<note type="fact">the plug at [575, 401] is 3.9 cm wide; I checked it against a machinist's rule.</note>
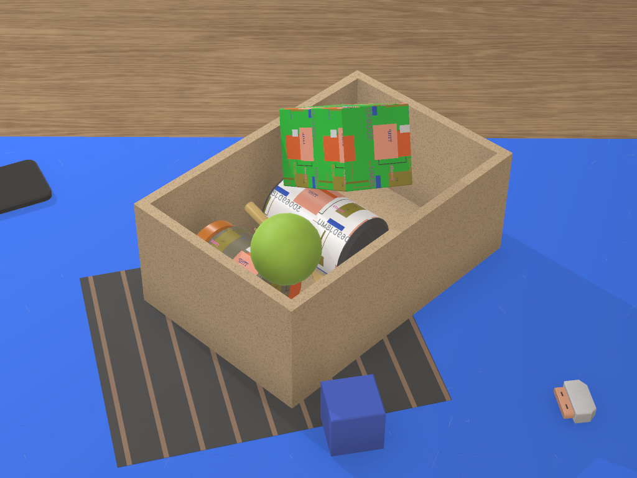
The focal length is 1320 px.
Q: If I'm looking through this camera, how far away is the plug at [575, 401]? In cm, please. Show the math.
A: Real size = 3.9 cm (given)
Edge pixels: (559, 408), (591, 396)
Size in the image = sqrt((591 - 559)**2 + (408 - 396)**2) = 34 px
Distance from the camera = focal length * real size / size in the image = 1320 * 3.9 / 34 = 151.4 cm
